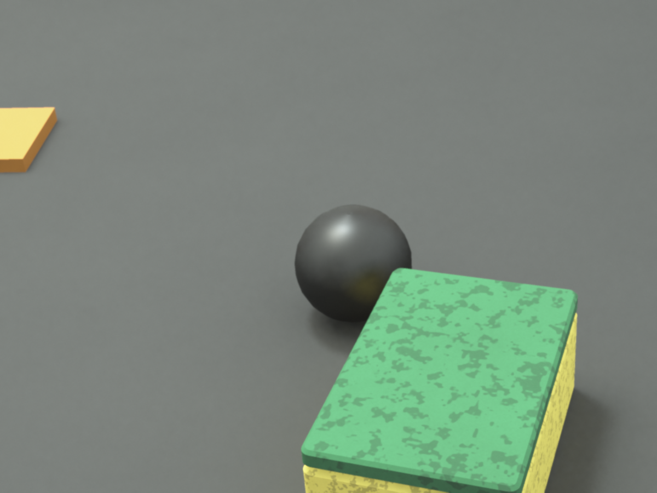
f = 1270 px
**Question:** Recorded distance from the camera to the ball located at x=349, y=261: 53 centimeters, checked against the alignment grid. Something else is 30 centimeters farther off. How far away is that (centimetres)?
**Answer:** 83 centimeters

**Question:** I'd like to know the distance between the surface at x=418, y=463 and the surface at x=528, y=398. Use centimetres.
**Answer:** 4.9 centimeters

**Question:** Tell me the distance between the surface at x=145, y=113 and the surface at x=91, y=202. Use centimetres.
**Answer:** 10.3 centimeters

